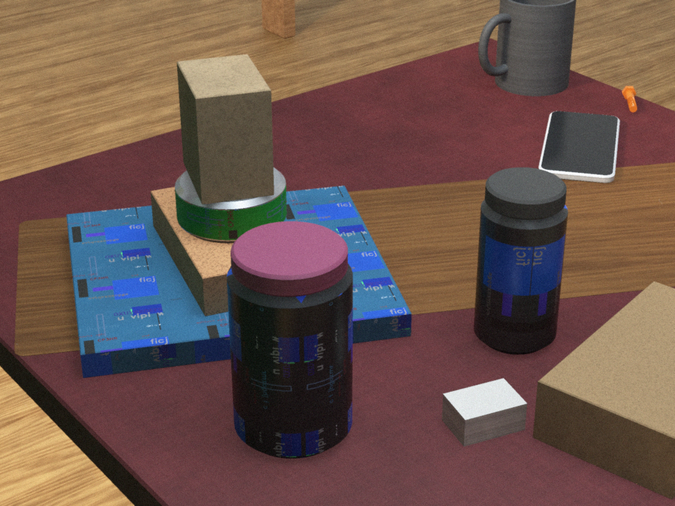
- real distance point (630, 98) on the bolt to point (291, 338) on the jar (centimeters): 67.7
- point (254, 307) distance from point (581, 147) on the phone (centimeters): 55.1
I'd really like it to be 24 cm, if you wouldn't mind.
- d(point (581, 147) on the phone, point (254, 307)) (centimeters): 55.1
